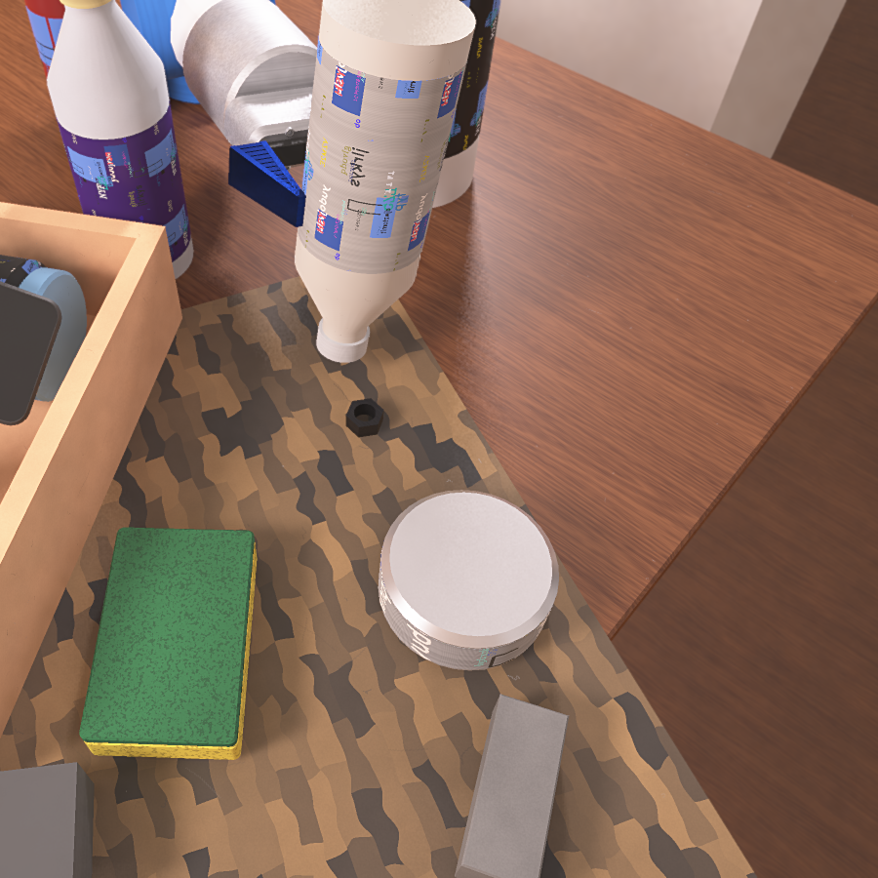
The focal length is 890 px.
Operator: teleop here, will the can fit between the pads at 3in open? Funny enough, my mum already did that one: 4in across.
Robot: No
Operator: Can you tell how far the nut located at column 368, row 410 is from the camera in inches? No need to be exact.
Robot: 25in
